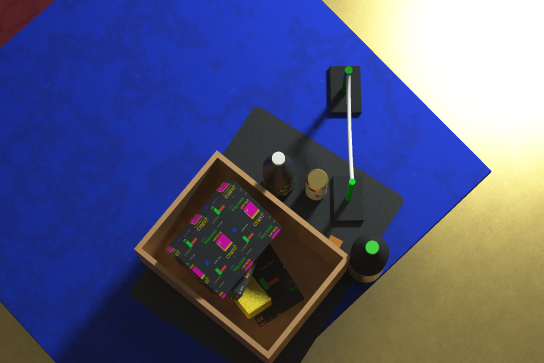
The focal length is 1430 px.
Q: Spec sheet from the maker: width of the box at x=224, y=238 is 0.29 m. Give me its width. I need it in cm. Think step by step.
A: Real size = 29.0 cm (as stated)
Answer: 29.0 cm
